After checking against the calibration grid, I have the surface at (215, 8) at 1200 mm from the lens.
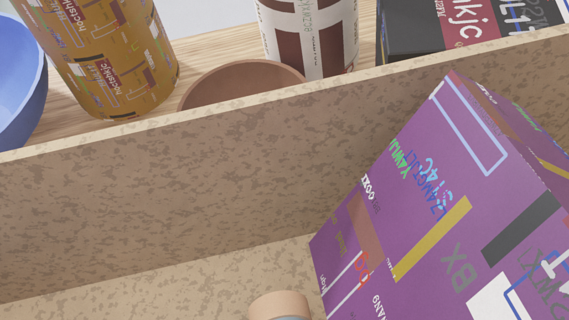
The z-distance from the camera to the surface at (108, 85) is 265 mm.
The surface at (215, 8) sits 1200 mm from the camera.
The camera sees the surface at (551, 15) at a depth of 193 mm.
